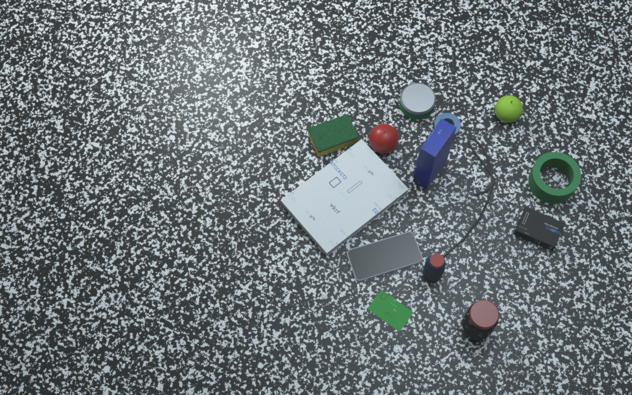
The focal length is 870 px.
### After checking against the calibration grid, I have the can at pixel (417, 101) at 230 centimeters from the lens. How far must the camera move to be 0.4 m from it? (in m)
1.9 m

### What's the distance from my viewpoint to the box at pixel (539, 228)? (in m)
2.17 m

